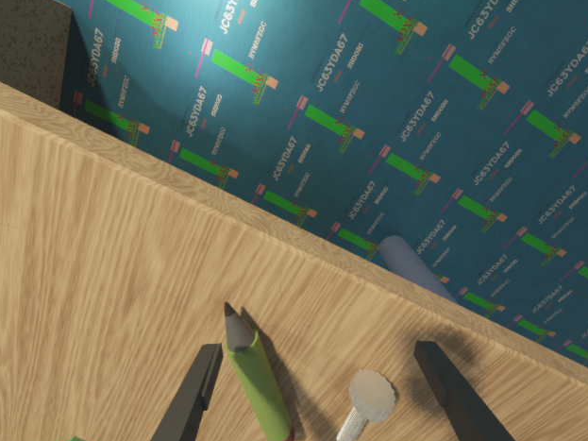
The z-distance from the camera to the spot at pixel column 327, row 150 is 27 inches.
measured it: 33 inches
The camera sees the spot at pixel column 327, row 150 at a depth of 33 inches.
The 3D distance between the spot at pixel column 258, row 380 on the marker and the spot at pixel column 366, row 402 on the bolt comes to 3 inches.
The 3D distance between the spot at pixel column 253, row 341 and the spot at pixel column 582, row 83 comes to 47 inches.
